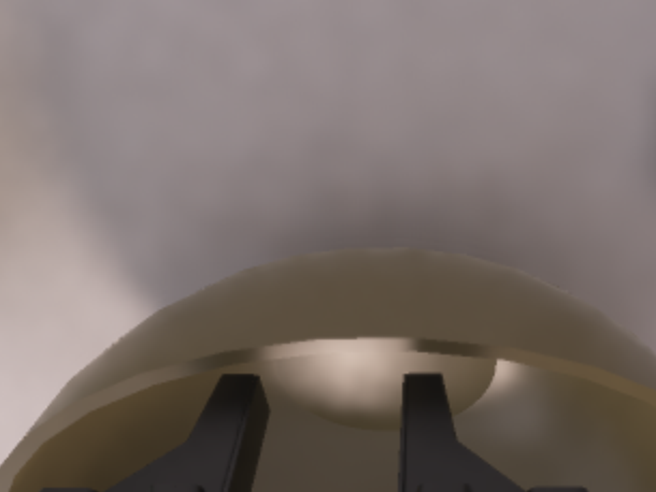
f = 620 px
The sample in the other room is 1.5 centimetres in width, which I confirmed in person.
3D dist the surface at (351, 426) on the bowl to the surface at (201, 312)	11 centimetres
